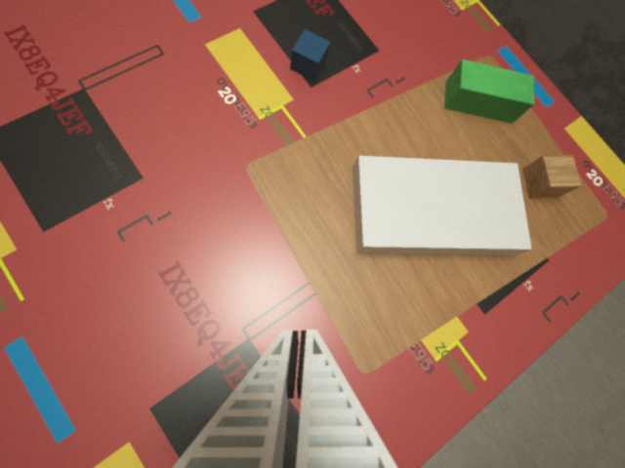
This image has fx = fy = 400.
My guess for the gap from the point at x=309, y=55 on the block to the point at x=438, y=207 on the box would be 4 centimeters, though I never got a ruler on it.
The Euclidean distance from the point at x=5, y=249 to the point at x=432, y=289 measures 45 centimeters.
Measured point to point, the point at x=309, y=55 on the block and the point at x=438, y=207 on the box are 24 centimeters apart.
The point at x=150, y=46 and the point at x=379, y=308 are 42 centimeters apart.
